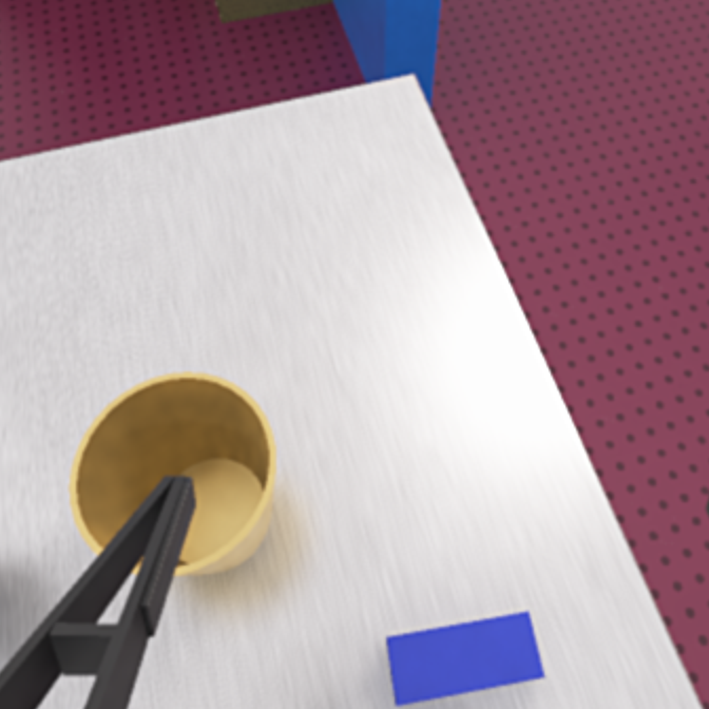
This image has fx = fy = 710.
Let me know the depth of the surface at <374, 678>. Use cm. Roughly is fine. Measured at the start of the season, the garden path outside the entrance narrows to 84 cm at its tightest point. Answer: 37
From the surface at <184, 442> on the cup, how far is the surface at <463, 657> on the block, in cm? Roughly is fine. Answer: 17
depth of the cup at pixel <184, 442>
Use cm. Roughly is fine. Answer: 39
